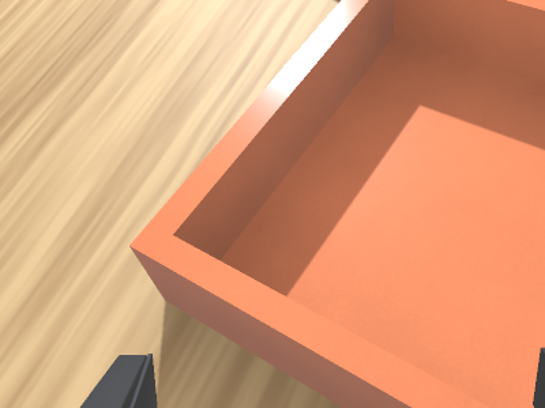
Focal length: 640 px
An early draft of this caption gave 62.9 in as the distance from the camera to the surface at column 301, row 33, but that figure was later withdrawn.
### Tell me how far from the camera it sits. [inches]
approx. 9.3 in

